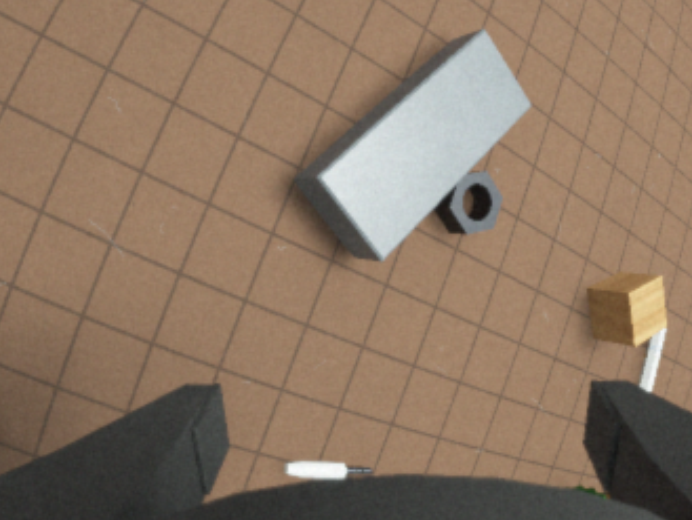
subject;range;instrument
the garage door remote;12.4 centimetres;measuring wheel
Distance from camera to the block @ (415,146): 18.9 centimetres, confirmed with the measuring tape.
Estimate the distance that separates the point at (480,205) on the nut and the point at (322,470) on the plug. 10.3 centimetres
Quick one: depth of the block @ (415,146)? 18.9 centimetres
